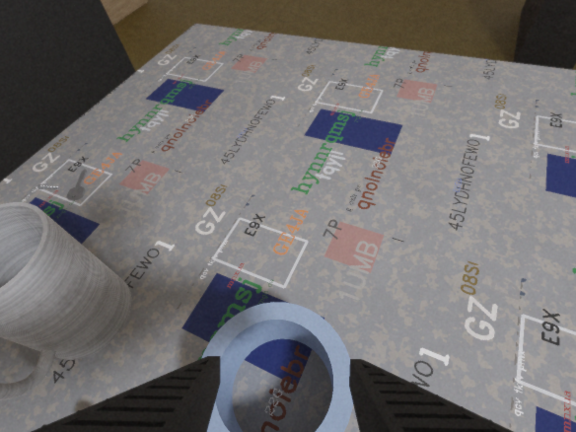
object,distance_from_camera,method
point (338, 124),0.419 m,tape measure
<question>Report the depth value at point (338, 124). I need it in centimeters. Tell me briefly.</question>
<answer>41.9 cm from the camera.</answer>
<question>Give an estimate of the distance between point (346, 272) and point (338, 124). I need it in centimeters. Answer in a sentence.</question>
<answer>It comes to 20.9 cm.</answer>
